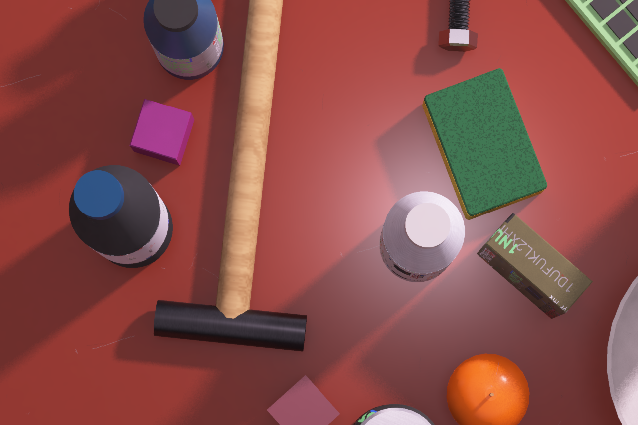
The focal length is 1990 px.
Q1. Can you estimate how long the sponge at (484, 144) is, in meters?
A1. 0.1

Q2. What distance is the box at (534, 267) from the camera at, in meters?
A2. 1.38

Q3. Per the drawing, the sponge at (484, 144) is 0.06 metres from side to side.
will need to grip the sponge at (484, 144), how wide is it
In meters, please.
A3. 0.06

